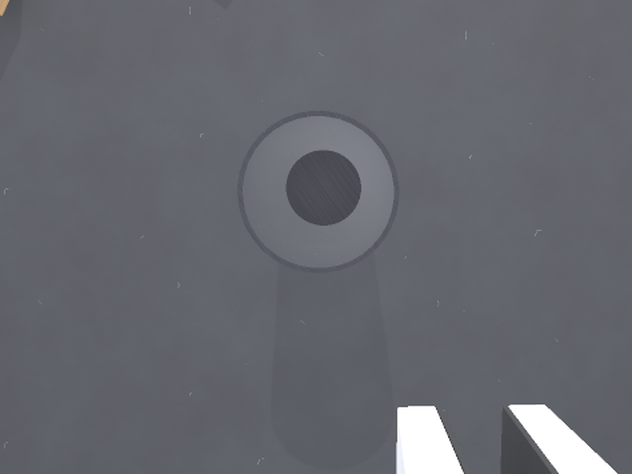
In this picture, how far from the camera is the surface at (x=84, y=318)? 0.431m
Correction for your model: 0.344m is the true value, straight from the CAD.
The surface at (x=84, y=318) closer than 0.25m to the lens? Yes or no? no
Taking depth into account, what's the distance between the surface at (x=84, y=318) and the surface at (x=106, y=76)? 0.151m
